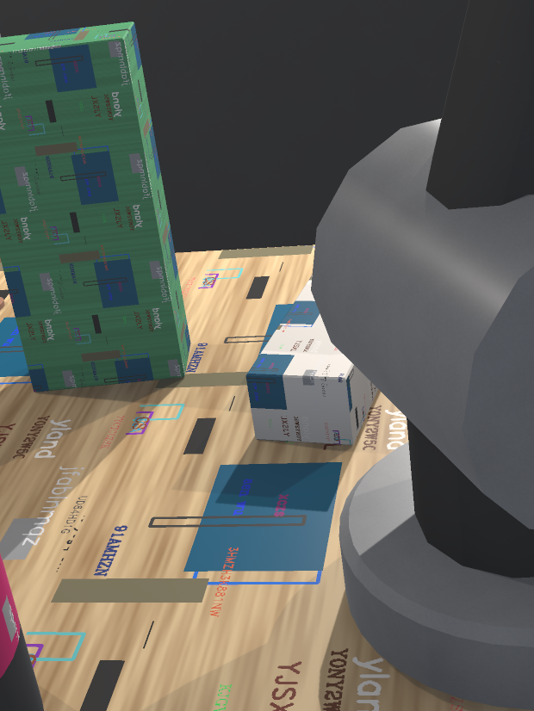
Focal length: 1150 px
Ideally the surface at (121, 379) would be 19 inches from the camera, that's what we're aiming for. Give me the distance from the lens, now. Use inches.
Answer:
24.9
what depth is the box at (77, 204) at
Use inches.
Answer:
23
